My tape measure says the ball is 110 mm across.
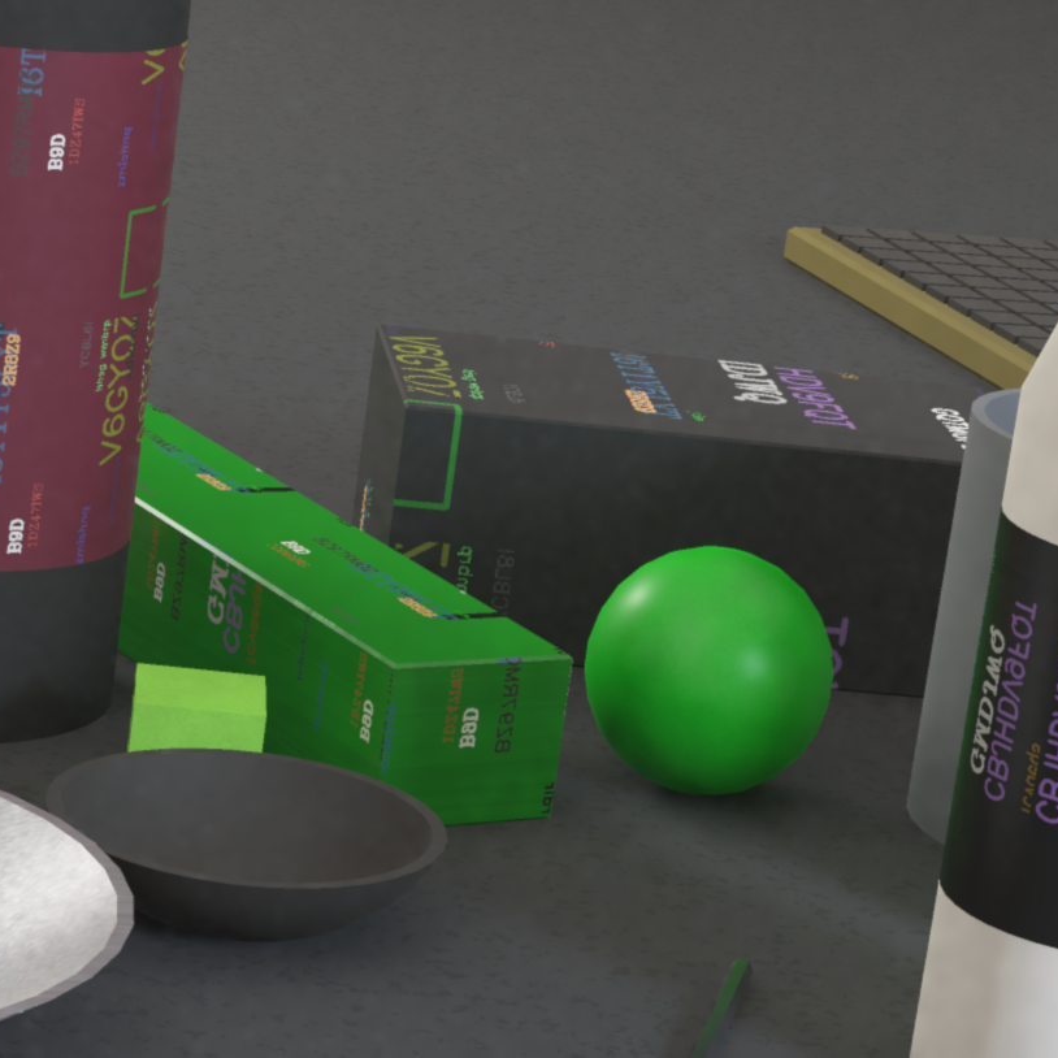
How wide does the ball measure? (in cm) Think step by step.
Physical span ≈ 11.0 cm (your figure)
No estimate is needed, so the answer is 11.0 cm.
